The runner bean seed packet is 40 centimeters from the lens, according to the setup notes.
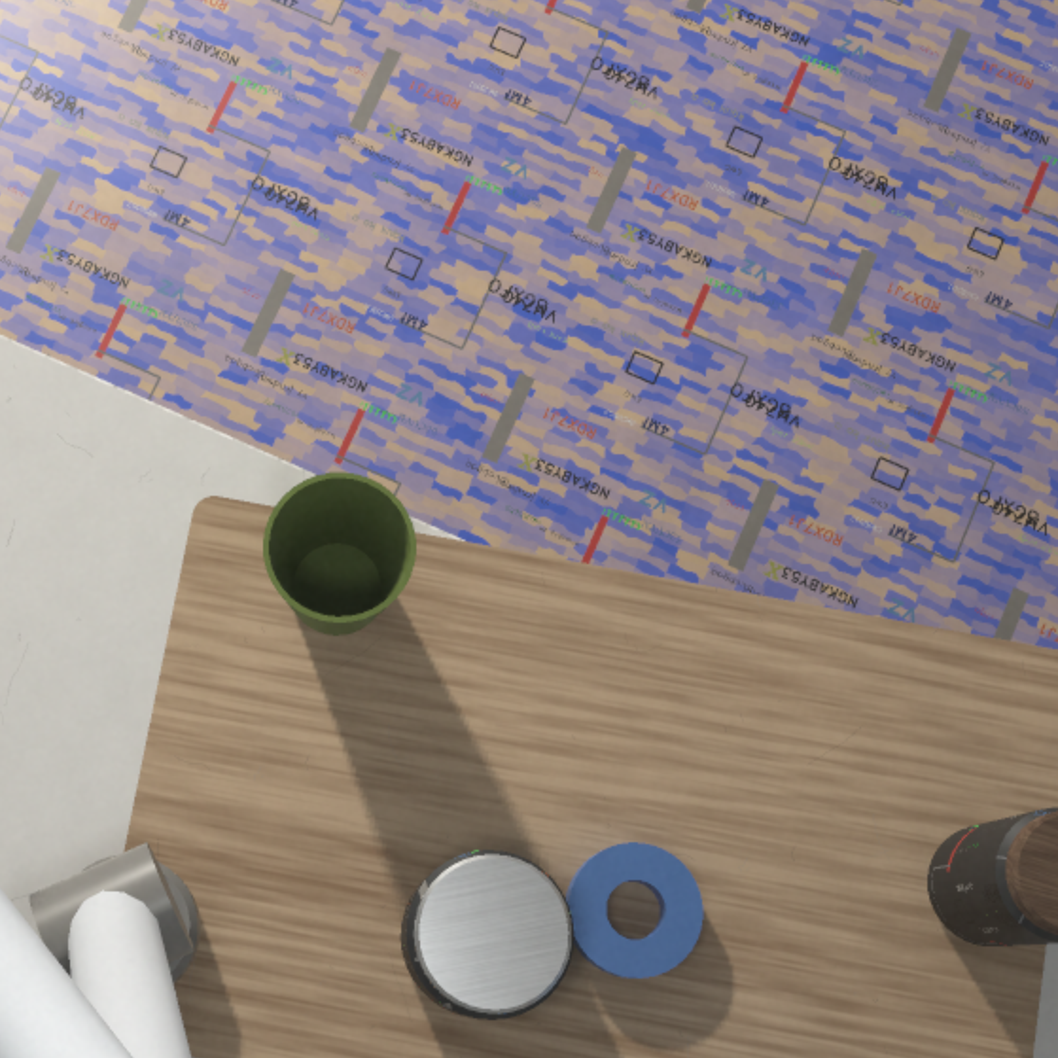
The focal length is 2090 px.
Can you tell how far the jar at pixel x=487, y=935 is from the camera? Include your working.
True size: about 8.5 cm
Endpoints: (402, 934), (572, 934)
Size in pixels = 572 - 402 = 170 px
Distance = focal length * true size / size in pixels = 2090 * 8.5 / 170 = 104.5 cm
